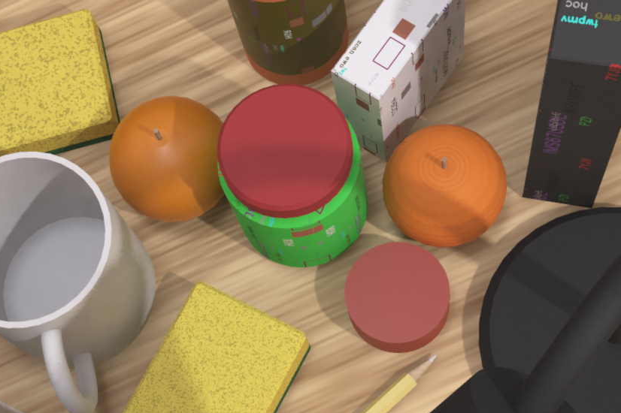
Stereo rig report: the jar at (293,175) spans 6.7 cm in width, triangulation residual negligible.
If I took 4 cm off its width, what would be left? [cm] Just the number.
2.7
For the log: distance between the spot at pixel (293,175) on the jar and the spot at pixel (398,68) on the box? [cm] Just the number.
7.4
